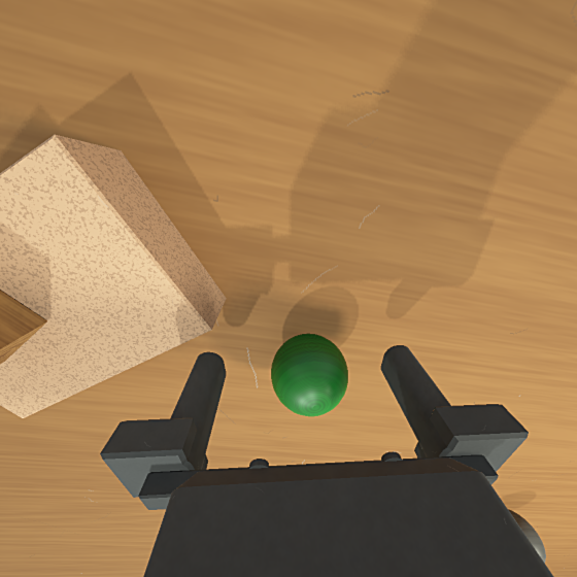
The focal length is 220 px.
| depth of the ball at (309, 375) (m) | 0.094 |
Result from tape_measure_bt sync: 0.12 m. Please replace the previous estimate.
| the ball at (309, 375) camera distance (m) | 0.12 |
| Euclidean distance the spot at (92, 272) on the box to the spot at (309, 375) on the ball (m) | 0.116 |
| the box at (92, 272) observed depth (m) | 0.096 |
